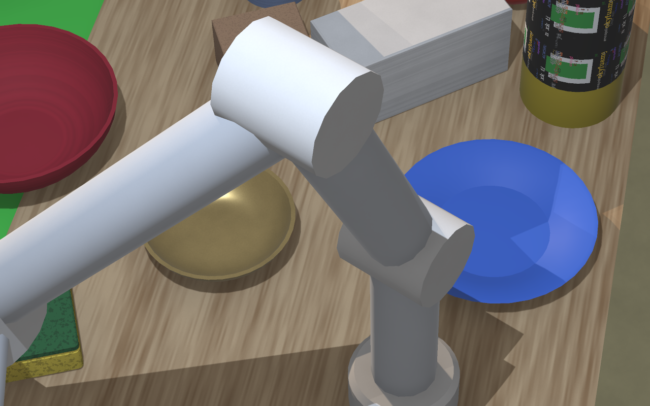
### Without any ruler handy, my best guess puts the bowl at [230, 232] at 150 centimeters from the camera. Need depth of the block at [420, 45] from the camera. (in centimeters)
Approx. 126 centimeters.

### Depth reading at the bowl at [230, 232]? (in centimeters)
Approx. 123.7 centimeters.

